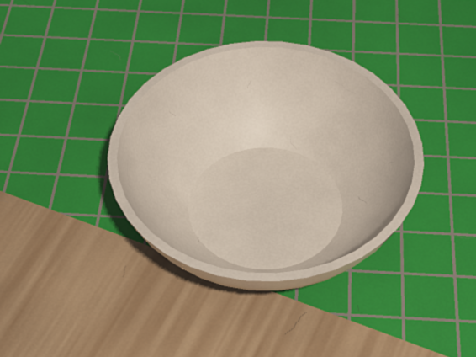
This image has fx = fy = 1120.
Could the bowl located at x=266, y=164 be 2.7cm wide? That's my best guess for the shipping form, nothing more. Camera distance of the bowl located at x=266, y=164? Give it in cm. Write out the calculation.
True size ≈ 10.2 cm
Endpoints: (108, 165), (423, 165)
Size in the image = 423 - 108 = 315 px
Depth = focal length * true size / size in the image = 1120 * 10.2 / 315 = 36.3 cm
